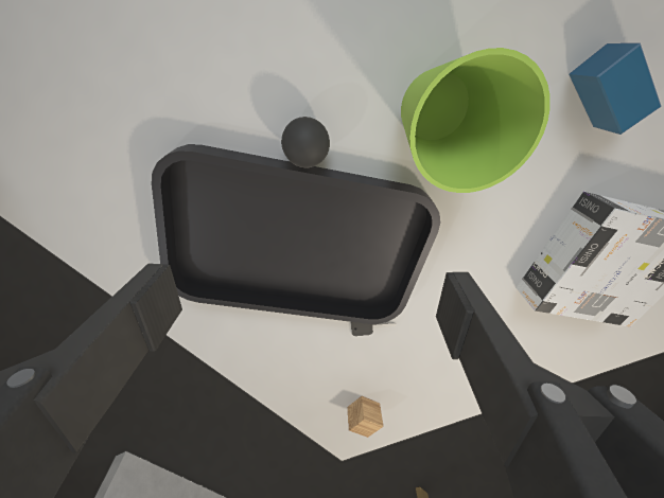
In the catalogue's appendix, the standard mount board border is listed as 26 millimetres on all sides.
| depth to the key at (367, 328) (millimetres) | 399 |
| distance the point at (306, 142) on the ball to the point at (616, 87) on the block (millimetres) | 233 |
